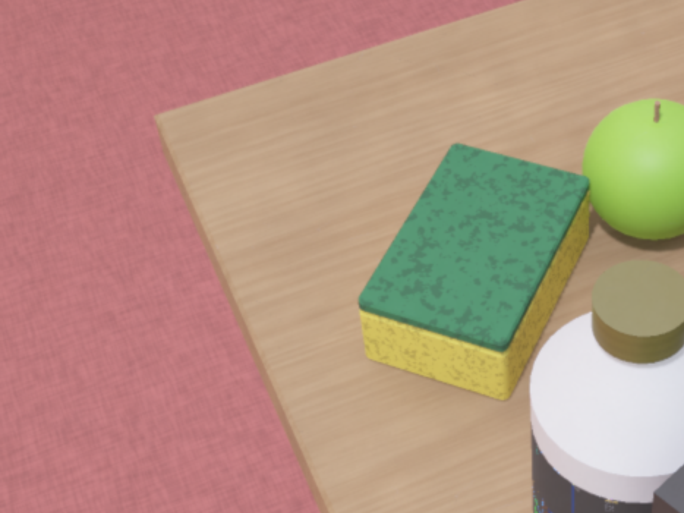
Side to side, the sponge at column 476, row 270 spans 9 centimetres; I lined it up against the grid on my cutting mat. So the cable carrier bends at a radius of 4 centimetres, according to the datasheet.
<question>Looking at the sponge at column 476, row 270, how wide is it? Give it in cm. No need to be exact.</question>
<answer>9 centimetres</answer>
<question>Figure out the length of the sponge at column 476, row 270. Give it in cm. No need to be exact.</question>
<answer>Roughly 13 centimetres</answer>
